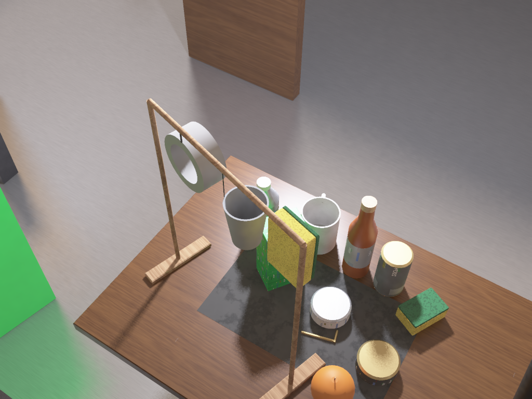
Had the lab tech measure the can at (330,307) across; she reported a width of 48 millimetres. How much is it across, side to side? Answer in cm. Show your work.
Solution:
True size = 4.8 cm (from the question)
No estimate is needed, so the answer is 4.8 cm.
